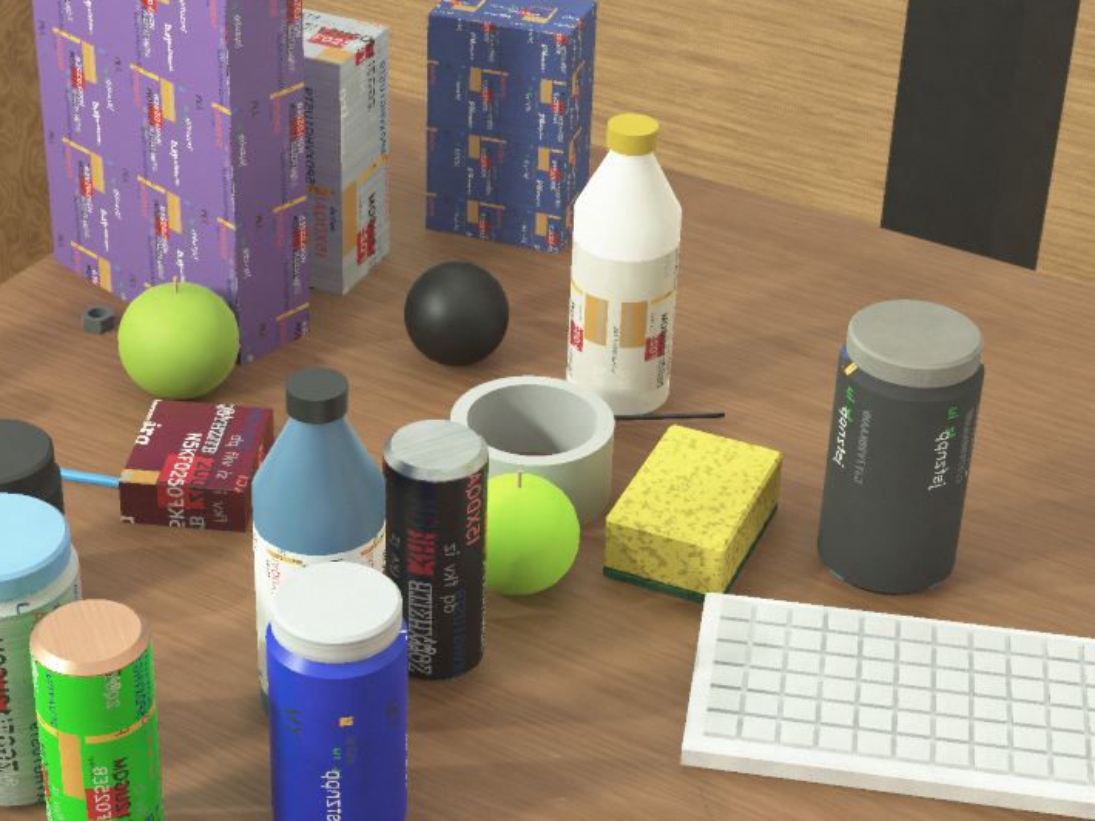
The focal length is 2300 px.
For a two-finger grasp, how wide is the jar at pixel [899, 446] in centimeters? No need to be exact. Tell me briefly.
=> About 7 centimeters.
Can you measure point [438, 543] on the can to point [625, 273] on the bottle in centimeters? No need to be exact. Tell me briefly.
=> Approximately 28 centimeters.
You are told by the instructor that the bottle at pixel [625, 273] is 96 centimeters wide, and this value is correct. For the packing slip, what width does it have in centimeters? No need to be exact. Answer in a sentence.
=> I think there's been a mix-up: it looks like 6 centimeters, not 96 centimeters.
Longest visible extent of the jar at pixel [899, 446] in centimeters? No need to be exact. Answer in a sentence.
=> It's about 16 centimeters long.
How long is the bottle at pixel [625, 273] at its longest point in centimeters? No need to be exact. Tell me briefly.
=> close to 19 centimeters
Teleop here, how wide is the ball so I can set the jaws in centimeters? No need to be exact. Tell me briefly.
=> Around 6 centimeters across.
